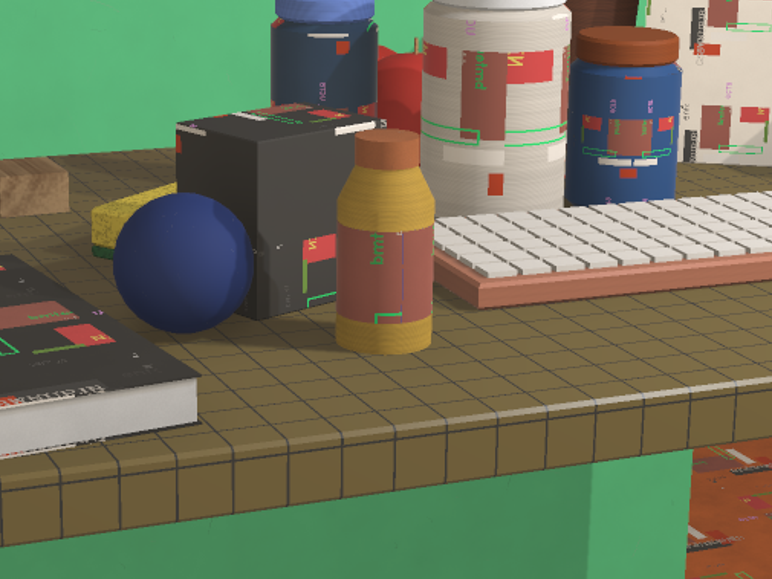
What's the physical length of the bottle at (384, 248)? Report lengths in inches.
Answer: 4.1 inches
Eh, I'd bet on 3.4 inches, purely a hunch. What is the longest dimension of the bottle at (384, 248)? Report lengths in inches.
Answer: 4.1 inches
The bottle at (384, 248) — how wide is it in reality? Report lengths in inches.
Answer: 1.7 inches
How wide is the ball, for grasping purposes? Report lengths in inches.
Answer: 2.5 inches
